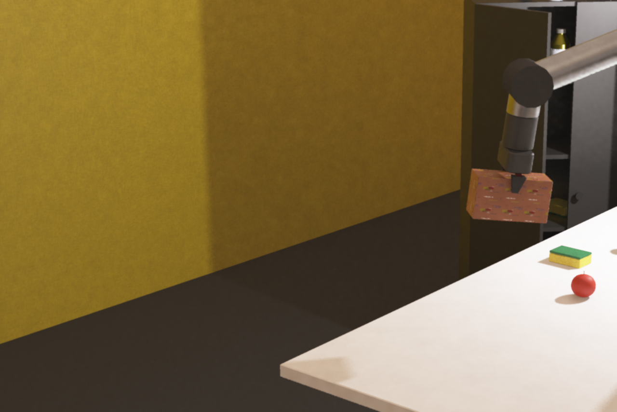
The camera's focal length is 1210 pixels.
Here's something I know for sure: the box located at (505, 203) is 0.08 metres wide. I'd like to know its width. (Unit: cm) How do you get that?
Actual size = 8.0 cm (from the question)
Answer: 8.0 cm
